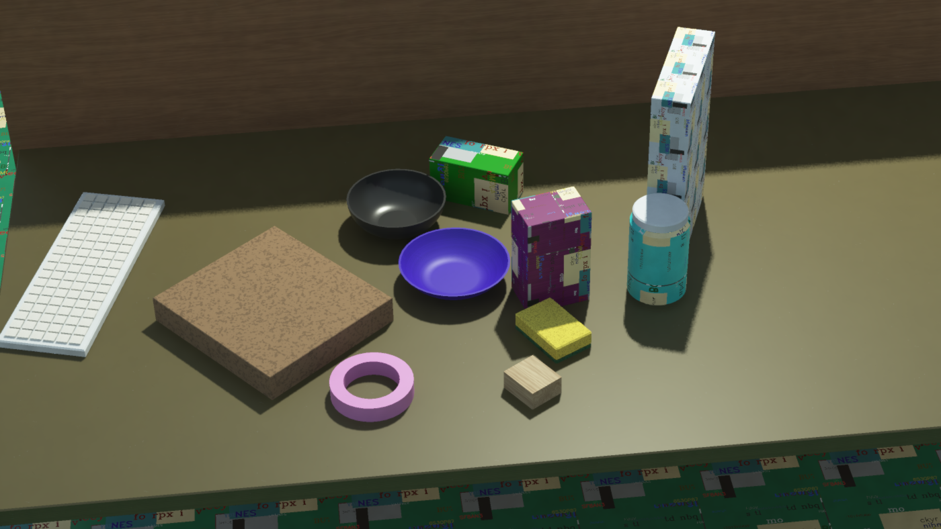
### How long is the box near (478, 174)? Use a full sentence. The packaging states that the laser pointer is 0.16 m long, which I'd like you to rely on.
Along its longest axis, the box near (478, 174) measures 0.14 m.

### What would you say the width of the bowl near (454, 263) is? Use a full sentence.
The width across the bowl near (454, 263) works out to 0.16 m.

